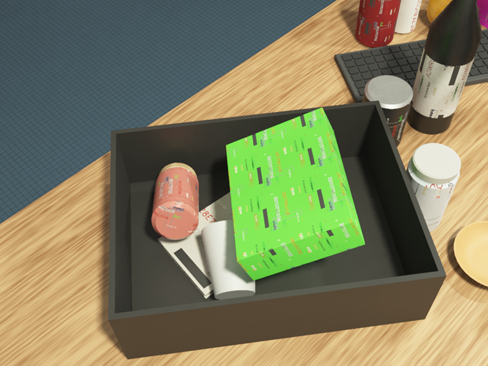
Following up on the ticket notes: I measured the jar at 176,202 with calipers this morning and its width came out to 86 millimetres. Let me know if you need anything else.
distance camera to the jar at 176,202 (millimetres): 1101
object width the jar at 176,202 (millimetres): 86
